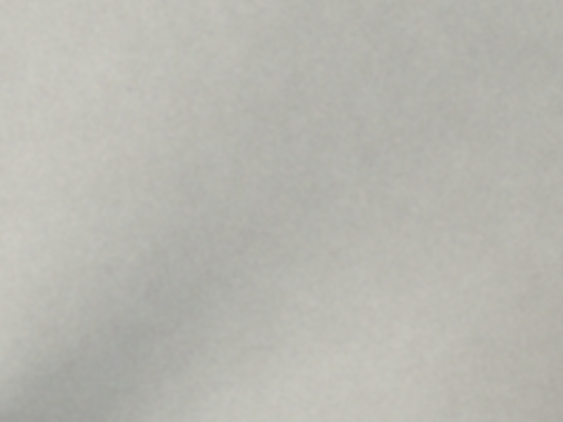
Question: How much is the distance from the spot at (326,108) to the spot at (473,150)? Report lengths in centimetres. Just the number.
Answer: 1.3

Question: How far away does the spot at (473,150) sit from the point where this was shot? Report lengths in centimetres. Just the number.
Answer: 6.9

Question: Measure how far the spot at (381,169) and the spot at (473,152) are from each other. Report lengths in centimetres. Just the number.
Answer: 0.8

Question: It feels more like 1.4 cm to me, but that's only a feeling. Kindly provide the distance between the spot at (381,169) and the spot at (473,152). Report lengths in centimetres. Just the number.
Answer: 0.8

